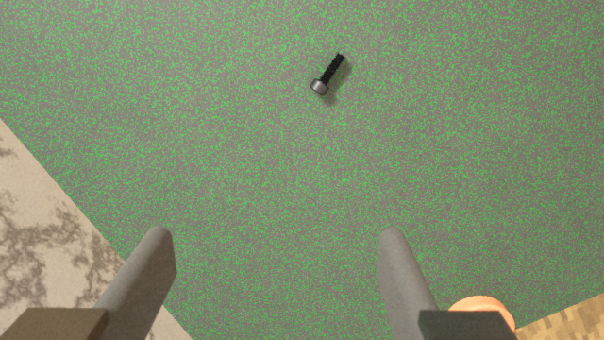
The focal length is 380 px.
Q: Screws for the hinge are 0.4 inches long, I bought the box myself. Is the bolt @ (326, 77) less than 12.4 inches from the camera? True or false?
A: False.
